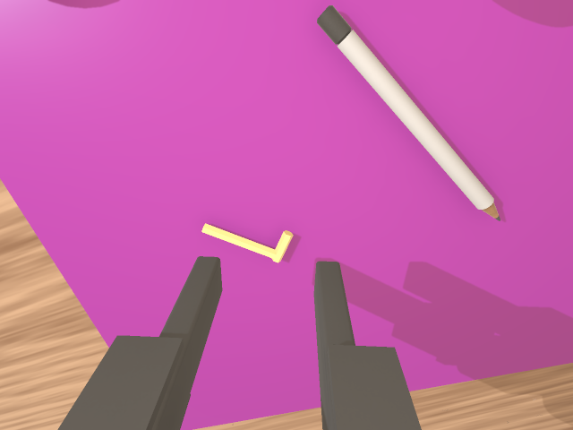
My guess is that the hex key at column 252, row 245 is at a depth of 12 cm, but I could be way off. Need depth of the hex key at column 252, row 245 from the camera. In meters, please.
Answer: Approx. 0.203 m.
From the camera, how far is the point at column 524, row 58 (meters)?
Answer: Approx. 0.164 m.
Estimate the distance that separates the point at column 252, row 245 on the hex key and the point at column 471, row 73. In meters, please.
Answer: Approx. 0.145 m.
